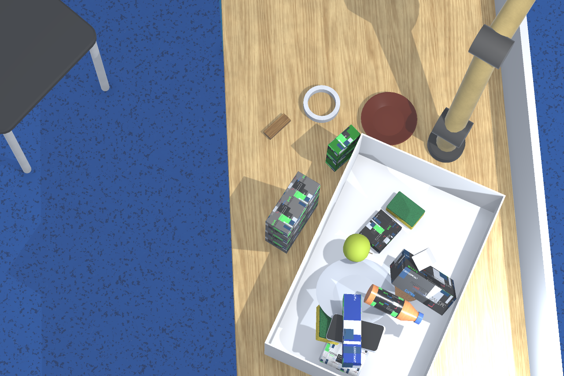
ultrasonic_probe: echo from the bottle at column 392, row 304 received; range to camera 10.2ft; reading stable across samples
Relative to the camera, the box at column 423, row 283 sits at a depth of 10.3ft.
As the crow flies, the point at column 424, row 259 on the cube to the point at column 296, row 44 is 2ft.
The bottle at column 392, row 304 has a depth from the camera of 10.2ft.
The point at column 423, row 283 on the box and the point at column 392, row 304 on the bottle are 0.3ft apart.
